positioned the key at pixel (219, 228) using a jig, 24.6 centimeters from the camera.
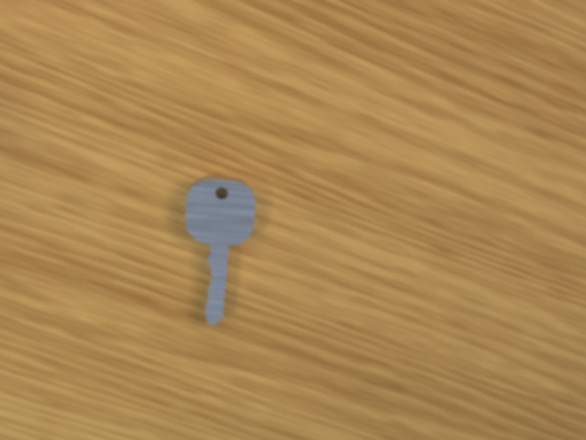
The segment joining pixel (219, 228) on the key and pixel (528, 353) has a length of 11.8 centimeters.
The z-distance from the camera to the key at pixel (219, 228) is 24.6 centimeters.
